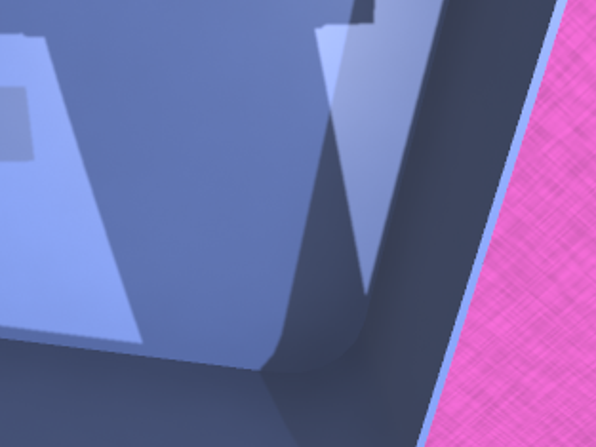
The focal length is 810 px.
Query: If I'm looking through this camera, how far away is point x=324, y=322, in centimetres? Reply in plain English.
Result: Roughly 30.7 centimeters from the viewpoint.
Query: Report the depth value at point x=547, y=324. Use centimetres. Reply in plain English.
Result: Maybe 32.1 centimeters.
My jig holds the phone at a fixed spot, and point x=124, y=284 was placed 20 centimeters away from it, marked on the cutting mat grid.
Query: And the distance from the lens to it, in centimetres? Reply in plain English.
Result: The depth is 20 centimeters.
